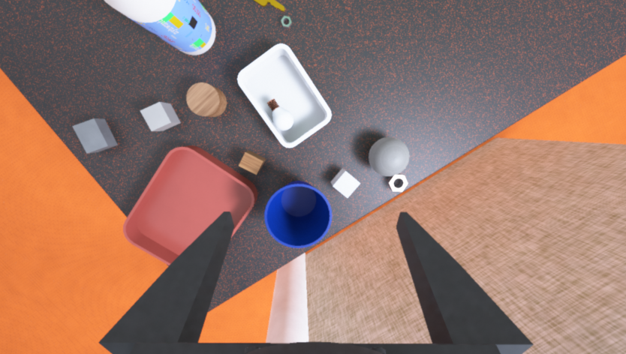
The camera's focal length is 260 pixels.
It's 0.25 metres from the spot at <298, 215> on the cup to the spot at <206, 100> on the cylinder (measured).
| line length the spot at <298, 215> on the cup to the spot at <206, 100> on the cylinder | 0.25 metres. |
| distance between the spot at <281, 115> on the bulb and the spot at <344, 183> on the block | 0.16 metres. |
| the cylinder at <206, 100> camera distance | 0.4 metres. |
